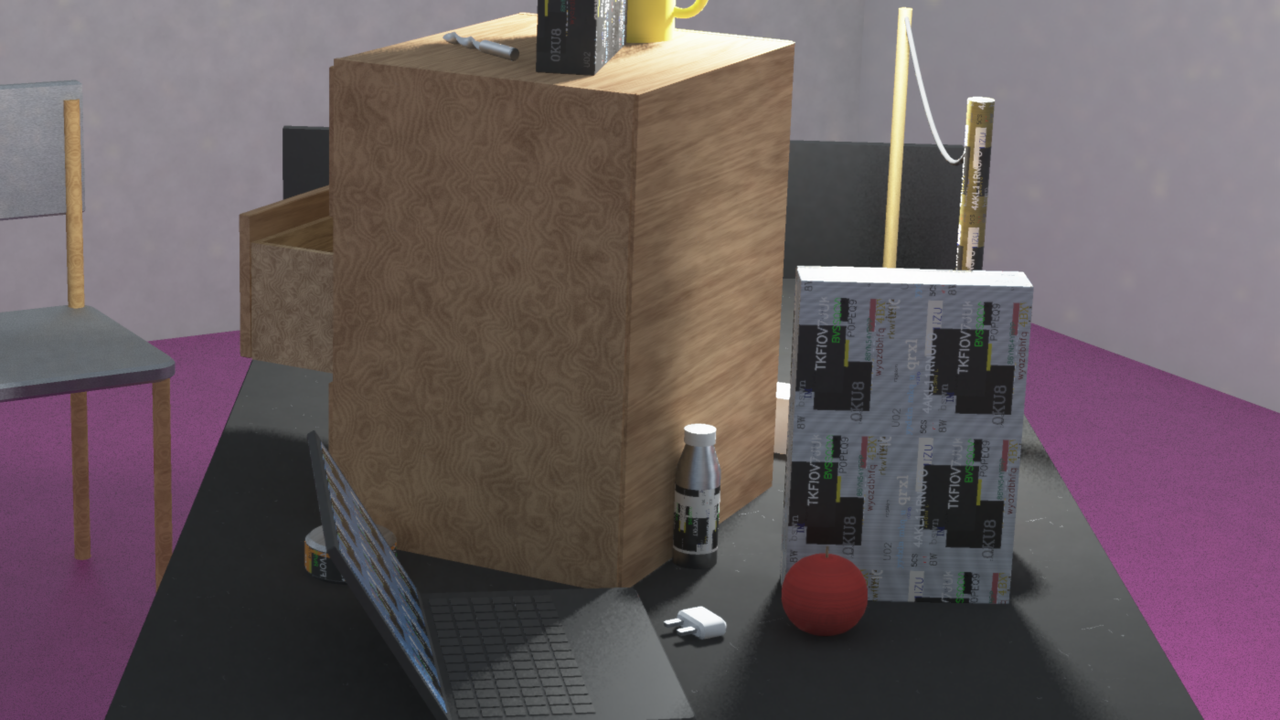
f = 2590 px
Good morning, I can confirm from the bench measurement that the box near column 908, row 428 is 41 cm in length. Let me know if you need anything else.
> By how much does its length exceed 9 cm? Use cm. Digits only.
32
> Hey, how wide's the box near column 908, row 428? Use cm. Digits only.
28
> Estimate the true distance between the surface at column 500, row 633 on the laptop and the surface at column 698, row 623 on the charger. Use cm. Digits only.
23
